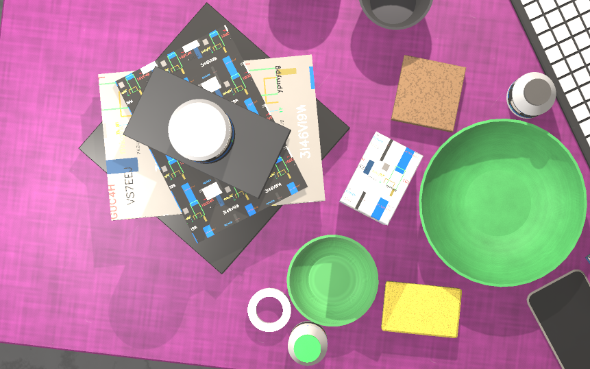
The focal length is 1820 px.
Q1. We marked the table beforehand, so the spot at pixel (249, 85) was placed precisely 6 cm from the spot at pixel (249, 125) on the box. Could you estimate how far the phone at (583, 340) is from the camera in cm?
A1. 234 cm.

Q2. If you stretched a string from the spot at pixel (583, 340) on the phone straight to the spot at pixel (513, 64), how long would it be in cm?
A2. 37 cm.

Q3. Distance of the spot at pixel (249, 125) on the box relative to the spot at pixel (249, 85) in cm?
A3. 6 cm.

